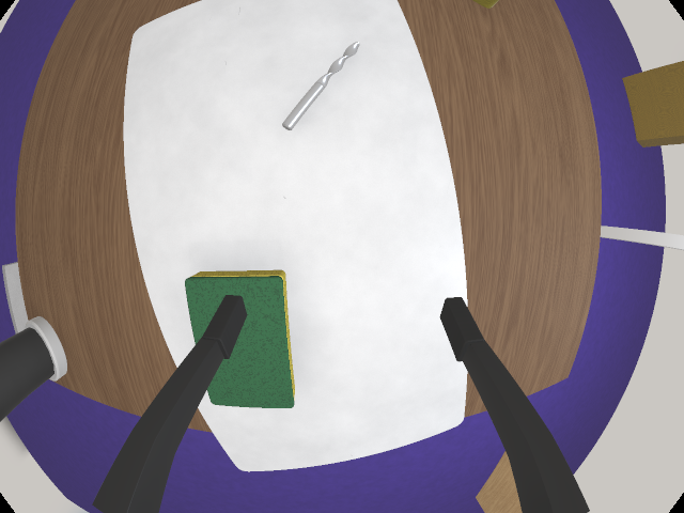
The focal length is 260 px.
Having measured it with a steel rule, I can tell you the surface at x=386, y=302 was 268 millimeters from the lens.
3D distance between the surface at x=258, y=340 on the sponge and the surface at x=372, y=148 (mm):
216
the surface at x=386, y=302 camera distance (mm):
268
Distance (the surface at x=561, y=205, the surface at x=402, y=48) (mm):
316
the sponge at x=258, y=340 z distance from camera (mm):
221
